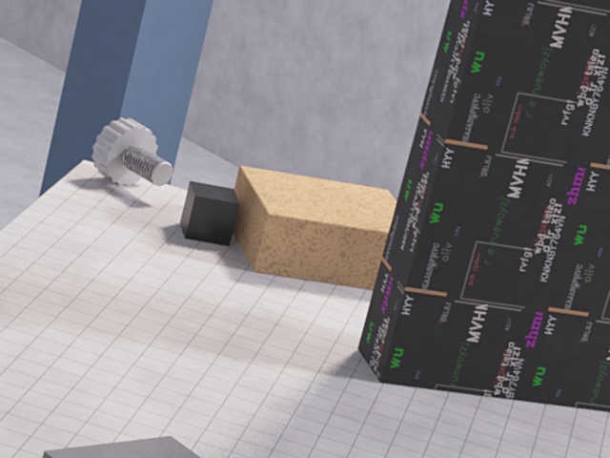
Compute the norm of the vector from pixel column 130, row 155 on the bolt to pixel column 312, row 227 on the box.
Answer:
about 18 cm
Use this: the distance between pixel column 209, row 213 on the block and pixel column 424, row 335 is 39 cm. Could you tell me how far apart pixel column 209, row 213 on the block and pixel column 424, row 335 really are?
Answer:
39 cm
